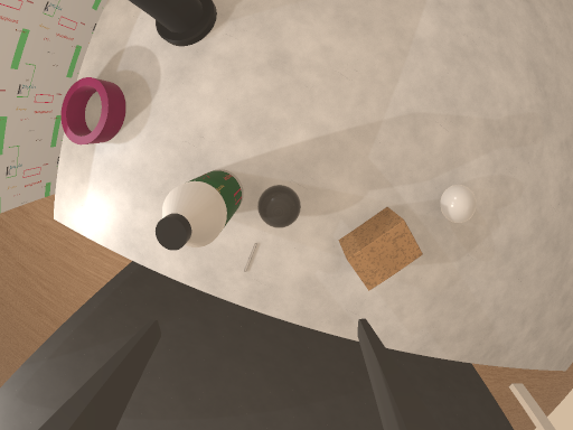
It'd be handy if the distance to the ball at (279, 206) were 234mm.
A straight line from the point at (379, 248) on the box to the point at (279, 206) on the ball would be 137mm long.
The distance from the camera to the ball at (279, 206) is 342mm.
